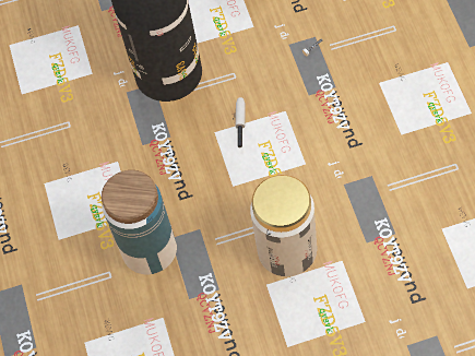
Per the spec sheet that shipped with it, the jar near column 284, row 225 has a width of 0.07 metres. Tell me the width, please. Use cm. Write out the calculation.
True size ≈ 7.0 cm (from the question)
There's nothing to calculate: the width is 7.0 cm.
